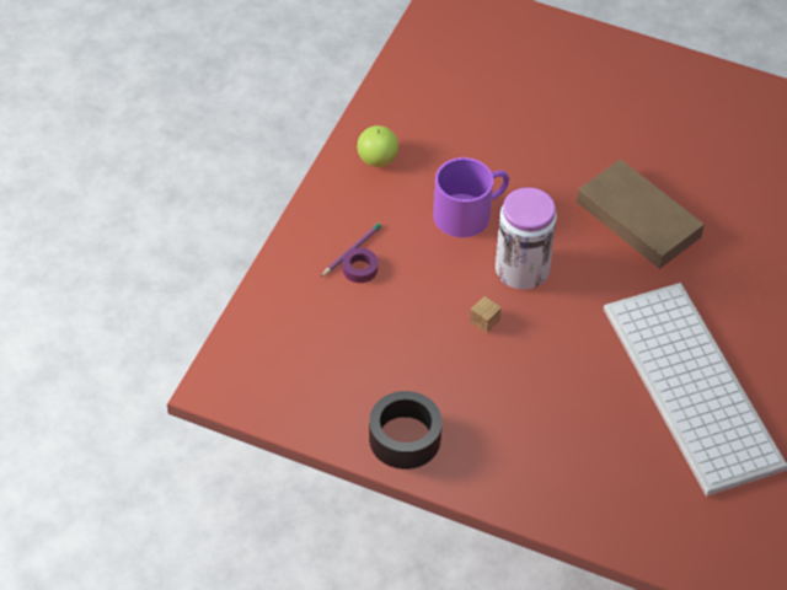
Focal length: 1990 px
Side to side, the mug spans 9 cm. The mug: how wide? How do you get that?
True span = 9.0 cm (as stated)
There's nothing to calculate: the width is 9.0 cm.
